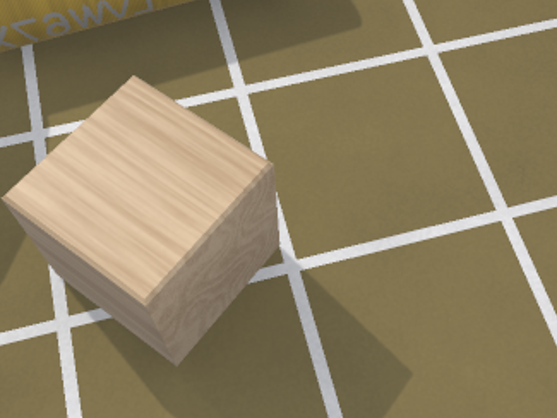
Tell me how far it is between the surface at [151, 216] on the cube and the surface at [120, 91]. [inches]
1
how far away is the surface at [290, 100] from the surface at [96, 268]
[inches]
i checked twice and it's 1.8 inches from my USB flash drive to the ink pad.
2.6
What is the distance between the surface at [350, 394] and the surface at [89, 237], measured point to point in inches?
2.1
